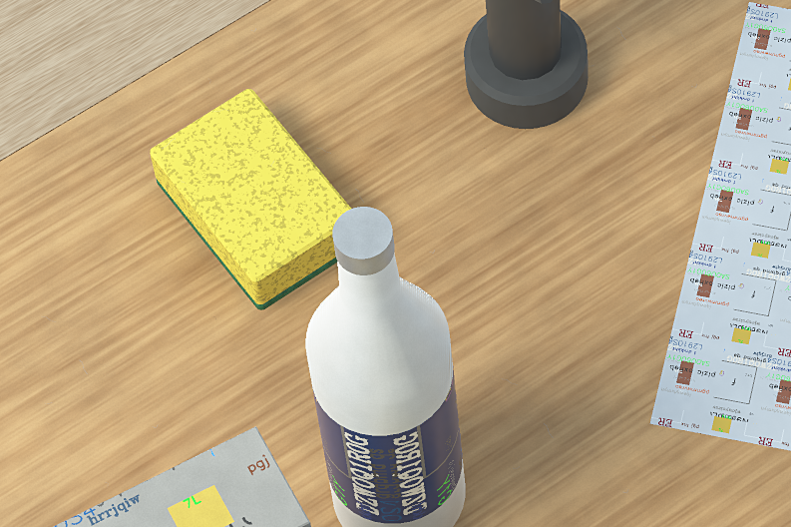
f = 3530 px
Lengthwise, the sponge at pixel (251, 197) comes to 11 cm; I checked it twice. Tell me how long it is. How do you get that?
Real size = 11.0 cm (given)
Answer: 11.0 cm
